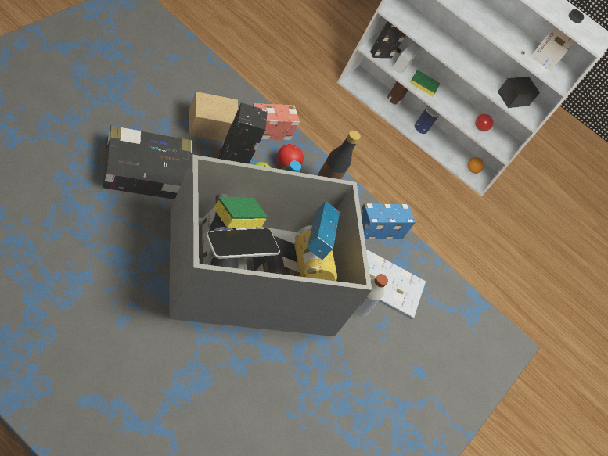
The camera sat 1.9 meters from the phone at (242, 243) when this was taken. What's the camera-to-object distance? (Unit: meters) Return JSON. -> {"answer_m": 1.9}
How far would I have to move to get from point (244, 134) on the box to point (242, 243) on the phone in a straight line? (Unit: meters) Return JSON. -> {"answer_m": 0.3}
